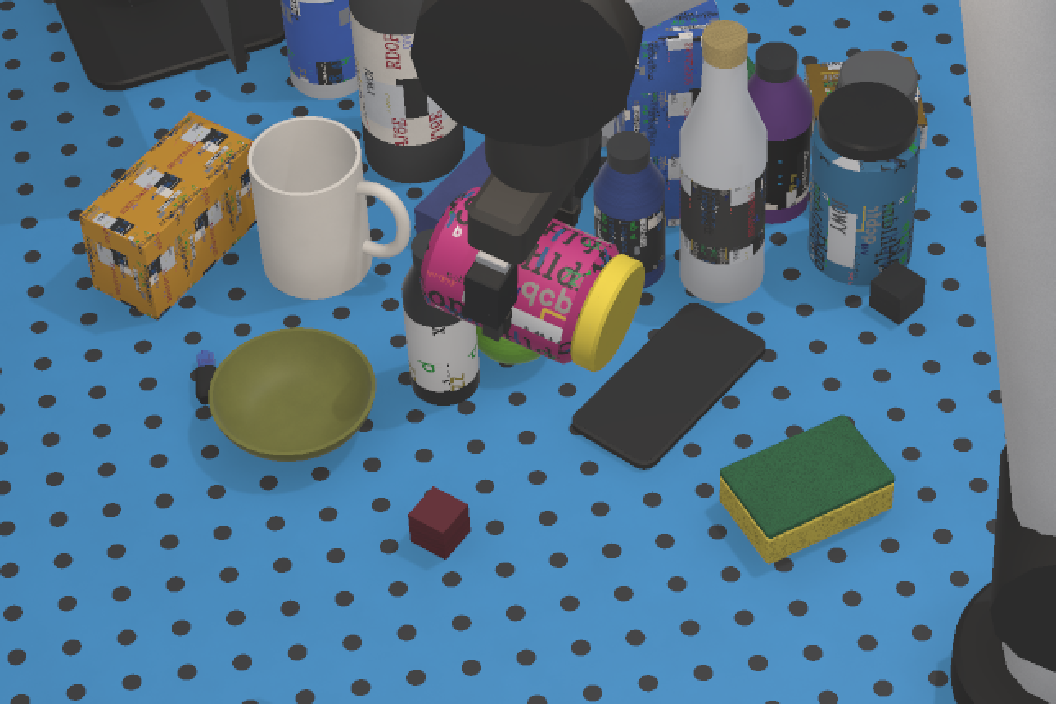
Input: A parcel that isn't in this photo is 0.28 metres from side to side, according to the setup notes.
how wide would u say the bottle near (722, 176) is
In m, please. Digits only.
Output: 0.06
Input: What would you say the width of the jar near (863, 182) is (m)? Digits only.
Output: 0.07
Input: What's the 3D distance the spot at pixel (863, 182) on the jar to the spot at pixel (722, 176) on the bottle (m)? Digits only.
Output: 0.1
